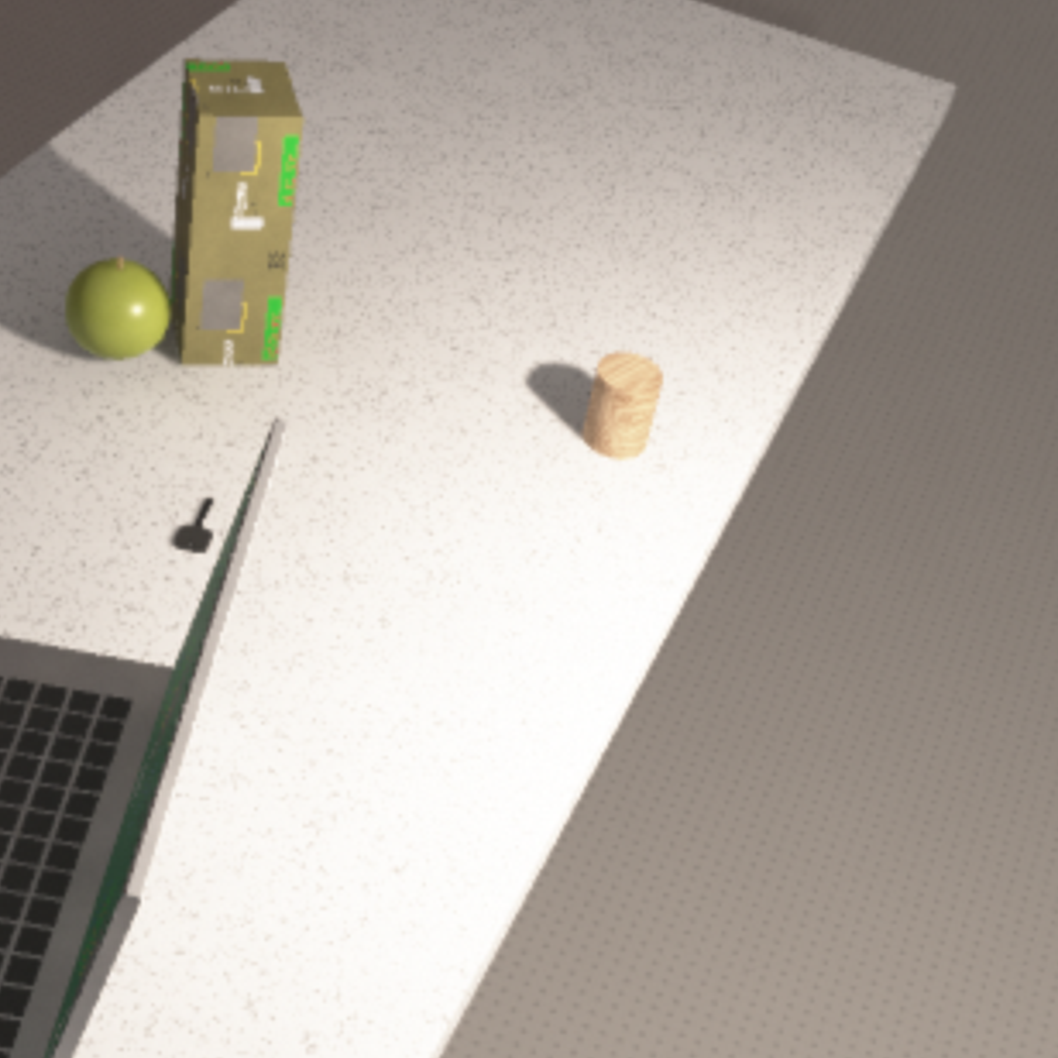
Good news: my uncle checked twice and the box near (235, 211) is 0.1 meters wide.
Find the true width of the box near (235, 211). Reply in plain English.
From what you told me, 0.1 meters.
